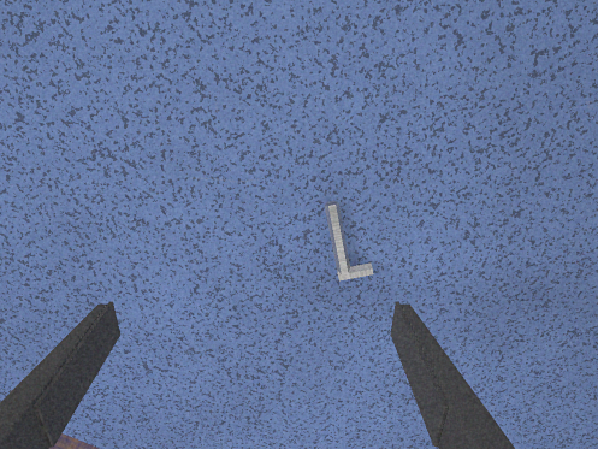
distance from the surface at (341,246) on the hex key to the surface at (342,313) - 42 millimetres
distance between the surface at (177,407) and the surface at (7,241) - 127 millimetres
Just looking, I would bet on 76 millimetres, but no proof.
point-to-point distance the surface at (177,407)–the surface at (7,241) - 127 millimetres
